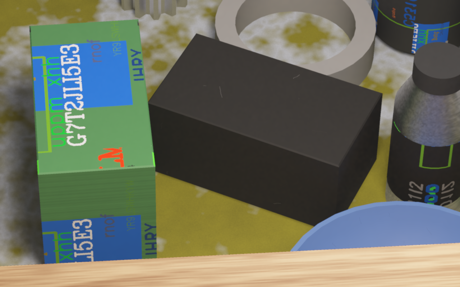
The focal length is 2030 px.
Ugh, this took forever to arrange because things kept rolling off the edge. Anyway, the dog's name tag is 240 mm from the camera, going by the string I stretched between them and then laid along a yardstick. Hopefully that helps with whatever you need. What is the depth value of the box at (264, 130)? ~1164 mm
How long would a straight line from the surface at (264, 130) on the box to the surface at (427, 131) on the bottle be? ~95 mm
